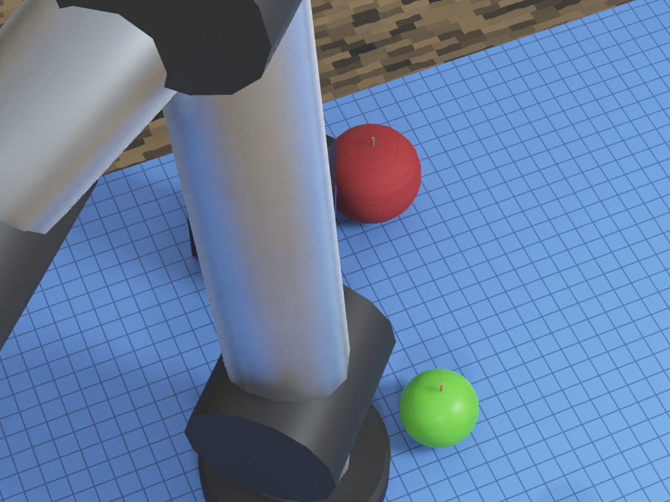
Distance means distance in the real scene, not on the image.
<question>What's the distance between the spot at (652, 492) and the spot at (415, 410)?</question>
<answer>approx. 191 mm</answer>
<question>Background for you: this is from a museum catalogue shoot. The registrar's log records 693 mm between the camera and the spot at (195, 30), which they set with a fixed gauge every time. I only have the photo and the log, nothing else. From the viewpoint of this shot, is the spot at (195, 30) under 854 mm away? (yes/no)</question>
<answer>yes</answer>
